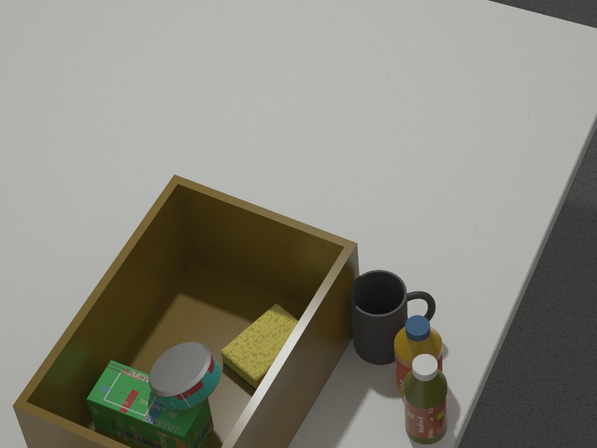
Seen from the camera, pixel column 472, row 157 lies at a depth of 252 centimetres.
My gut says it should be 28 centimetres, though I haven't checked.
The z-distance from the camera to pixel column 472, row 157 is 252 centimetres.
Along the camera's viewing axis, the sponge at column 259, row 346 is 232 centimetres out.
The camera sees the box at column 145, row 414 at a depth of 222 centimetres.
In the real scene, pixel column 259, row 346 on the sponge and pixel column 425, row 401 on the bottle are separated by 25 centimetres, point to point.
